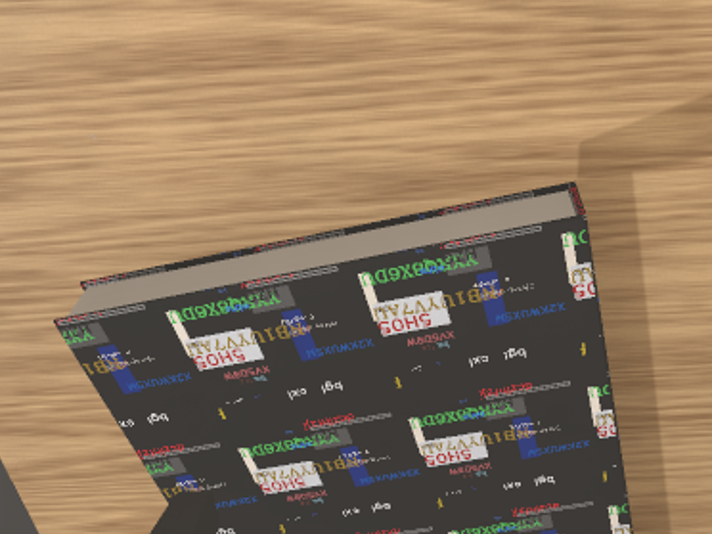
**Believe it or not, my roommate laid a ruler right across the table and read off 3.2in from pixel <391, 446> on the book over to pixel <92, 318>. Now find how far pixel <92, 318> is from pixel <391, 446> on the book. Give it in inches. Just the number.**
3.2

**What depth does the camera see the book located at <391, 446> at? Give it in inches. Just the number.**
8

